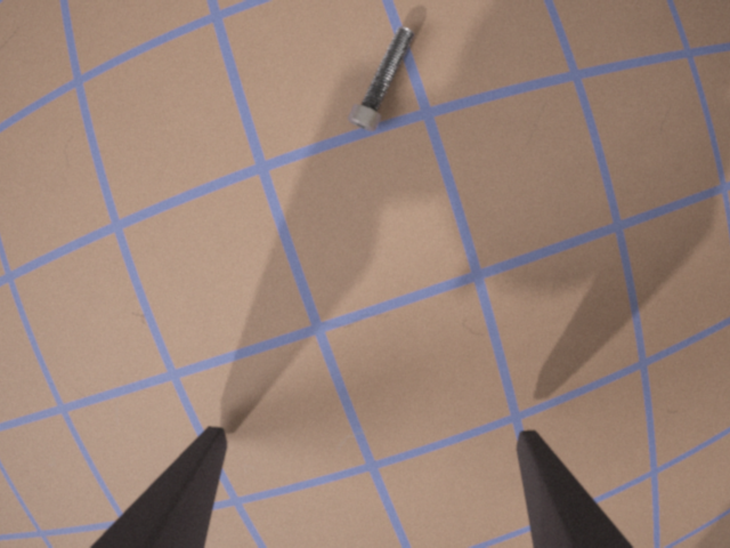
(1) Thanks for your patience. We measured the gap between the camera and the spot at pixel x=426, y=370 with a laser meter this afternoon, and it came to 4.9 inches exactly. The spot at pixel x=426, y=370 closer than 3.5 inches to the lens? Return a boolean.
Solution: False
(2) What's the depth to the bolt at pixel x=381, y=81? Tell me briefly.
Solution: The depth of the bolt at pixel x=381, y=81 is 4.2 inches.
